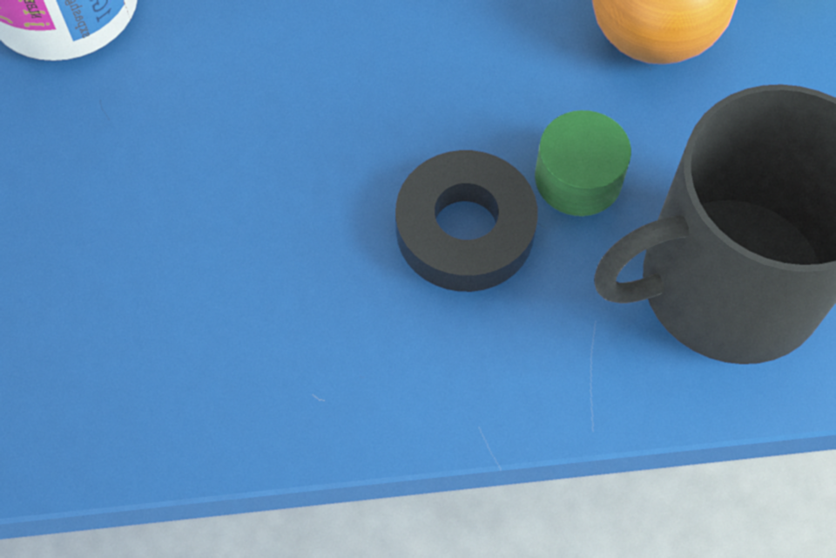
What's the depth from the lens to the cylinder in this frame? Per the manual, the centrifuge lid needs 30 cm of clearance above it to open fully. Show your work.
Actual span ≈ 4.4 cm
Edges: (538, 154), (626, 172)
Span in pixels = √((626 − 538)² + (172 − 154)²) = 90 px
Focal length ≈ 1210 px
Depth = focal length × actual span ÷ span in pixels = 1210 × 4.4 ÷ 90 = 59.2 cm
